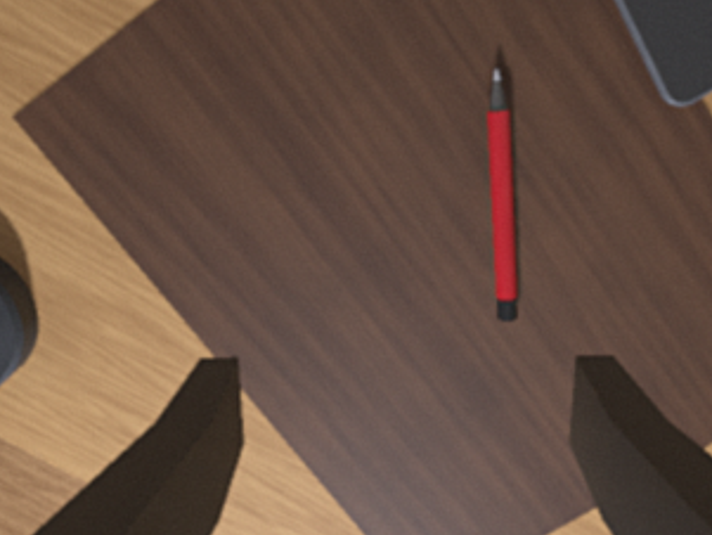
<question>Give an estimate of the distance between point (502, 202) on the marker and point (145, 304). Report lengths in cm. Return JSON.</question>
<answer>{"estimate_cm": 20.8}</answer>
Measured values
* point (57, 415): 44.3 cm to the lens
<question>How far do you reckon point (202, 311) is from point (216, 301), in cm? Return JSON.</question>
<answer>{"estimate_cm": 1}</answer>
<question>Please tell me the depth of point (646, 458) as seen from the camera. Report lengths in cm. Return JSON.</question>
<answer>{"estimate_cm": 10.7}</answer>
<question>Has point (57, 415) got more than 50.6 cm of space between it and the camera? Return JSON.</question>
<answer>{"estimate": false}</answer>
